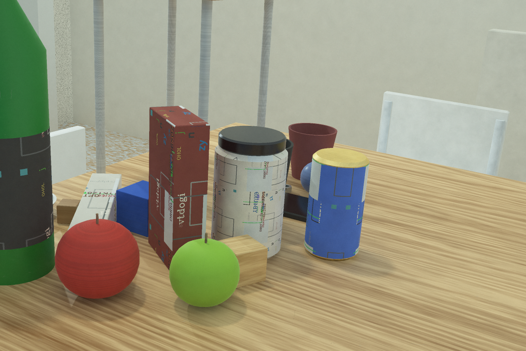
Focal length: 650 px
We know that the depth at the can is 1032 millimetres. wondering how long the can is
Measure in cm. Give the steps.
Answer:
Depth = 103.2 cm (your figure)
Edges: (329, 260), (342, 148)
Size in pixels = √((342 − 329)² + (260 − 148)²) = 113 px
Physical size = depth × size in pixels / focal length = 103.2 × 113 / 650 = 17.9 cm
